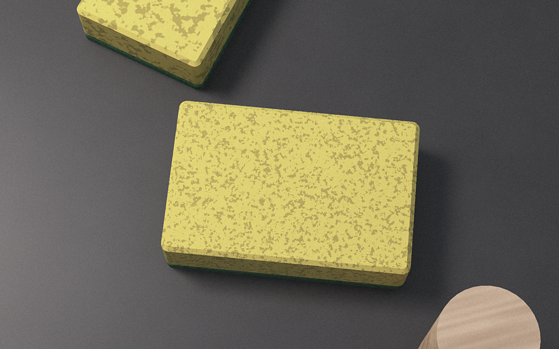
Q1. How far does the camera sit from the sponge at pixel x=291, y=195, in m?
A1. Around 0.541 metres.

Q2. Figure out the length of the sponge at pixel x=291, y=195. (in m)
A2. Around 0.111 metres.

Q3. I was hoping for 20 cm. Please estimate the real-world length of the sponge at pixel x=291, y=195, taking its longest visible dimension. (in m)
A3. Around 0.111 metres.

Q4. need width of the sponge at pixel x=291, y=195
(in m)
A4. Around 0.078 metres.

